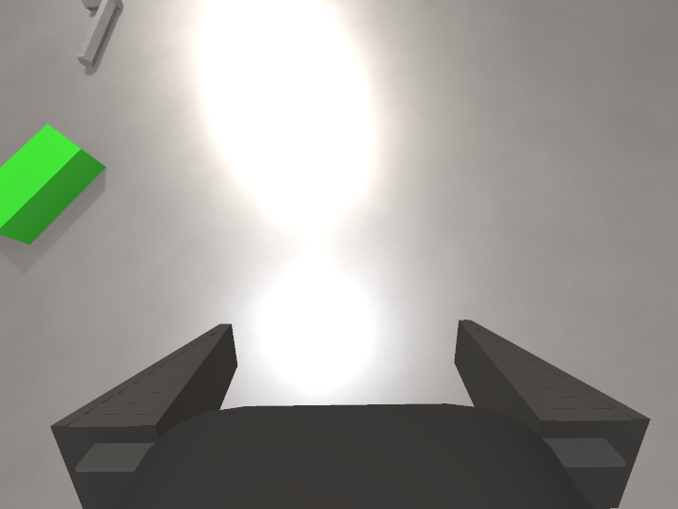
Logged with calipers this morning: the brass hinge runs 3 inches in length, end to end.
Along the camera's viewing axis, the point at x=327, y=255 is 6 inches out.
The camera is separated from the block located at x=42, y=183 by 6 inches.
